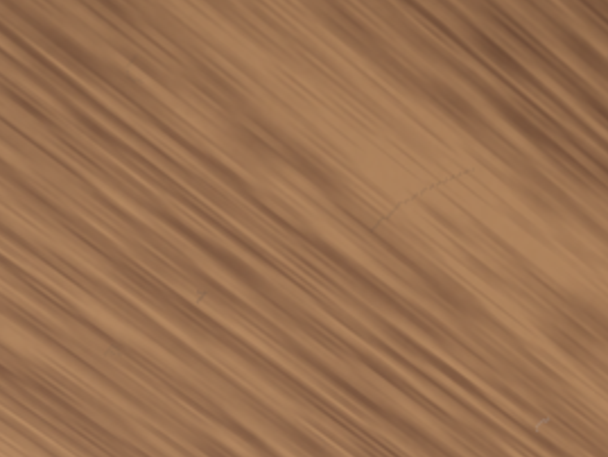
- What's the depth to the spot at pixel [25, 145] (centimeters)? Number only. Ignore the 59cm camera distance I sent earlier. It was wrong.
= 18.5
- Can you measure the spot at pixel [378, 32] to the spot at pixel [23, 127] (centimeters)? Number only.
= 6.1
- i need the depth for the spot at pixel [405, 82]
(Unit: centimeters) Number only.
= 18.7
